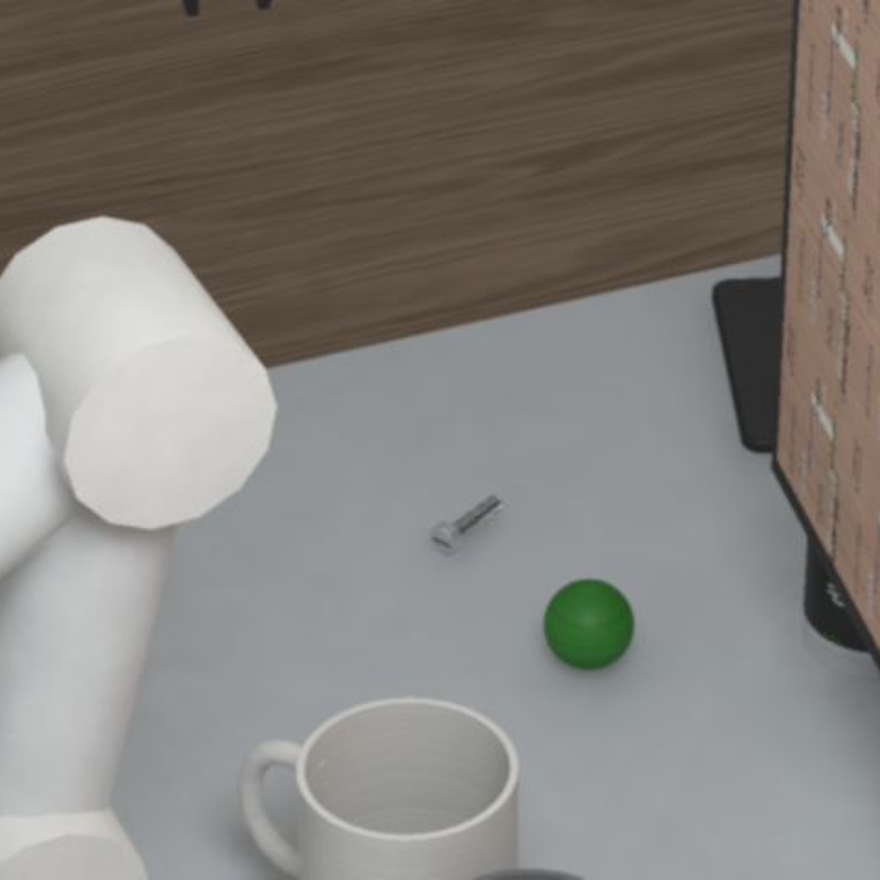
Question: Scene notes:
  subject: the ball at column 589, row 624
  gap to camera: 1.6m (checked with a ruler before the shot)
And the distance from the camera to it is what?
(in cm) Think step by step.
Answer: Depth = 160.0 cm (from the question)
There's nothing to calculate: the depth is 160.0 cm.
